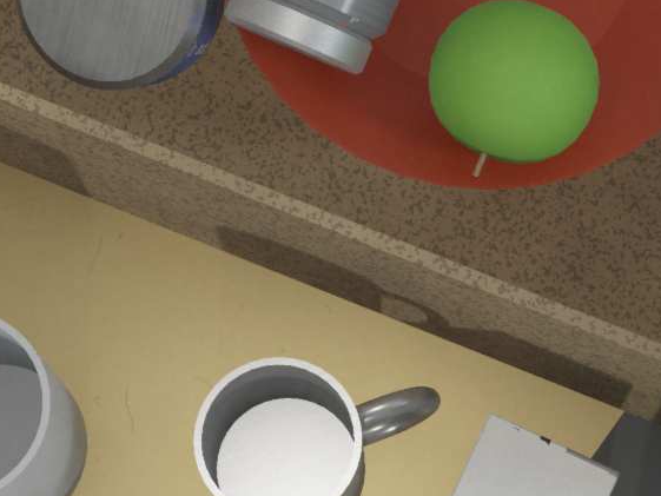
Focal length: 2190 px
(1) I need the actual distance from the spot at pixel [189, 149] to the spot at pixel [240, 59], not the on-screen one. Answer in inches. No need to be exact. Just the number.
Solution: 2
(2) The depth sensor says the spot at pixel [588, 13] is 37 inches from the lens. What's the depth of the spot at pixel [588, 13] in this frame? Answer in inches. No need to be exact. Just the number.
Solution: 37
